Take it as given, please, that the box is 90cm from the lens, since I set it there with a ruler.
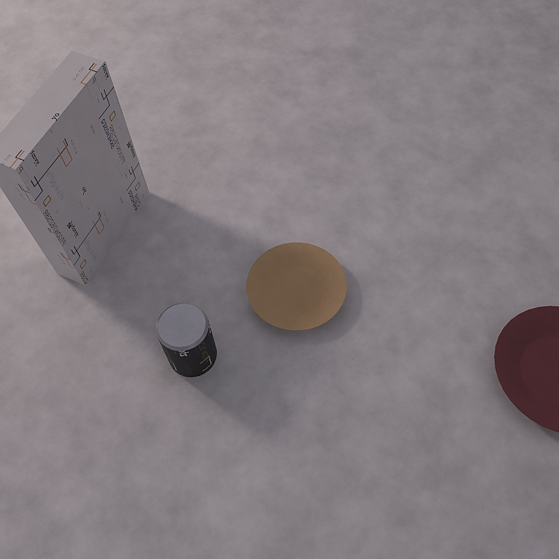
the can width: 7cm
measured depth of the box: 90cm
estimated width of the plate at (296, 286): 16cm
